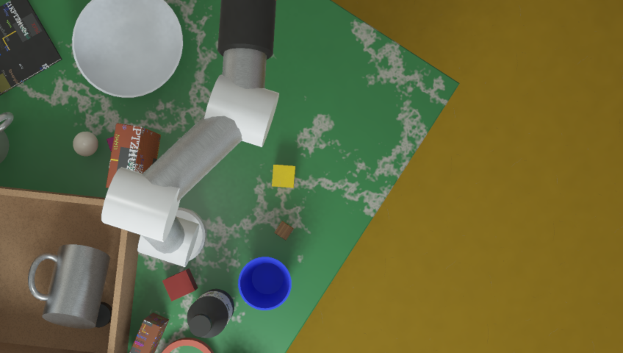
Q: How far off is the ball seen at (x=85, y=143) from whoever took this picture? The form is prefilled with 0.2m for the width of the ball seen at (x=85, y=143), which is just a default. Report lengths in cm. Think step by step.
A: True size ≈ 3.8 cm
Edge pixels: (76, 135), (94, 152)
Size in the image = √((94 - 76)² + (152 - 135)²) = 25 px
Focal length ≈ 990 px
Distance from the camera = focal length × true size / size in the image = 990 × 3.8 / 25 = 150.5 cm
